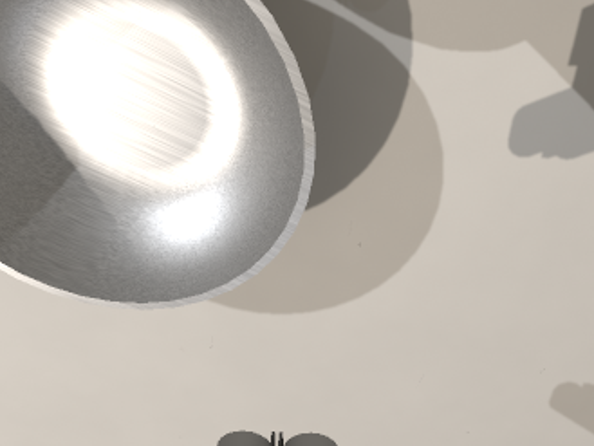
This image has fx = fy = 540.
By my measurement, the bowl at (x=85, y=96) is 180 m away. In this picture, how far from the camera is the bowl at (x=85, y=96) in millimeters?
That 180 m doesn't fit this picture. I'd estimate 183 mm.
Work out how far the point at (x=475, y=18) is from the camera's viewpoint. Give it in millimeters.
Approximately 161 mm.
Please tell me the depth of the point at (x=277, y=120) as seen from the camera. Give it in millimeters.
Around 167 mm.
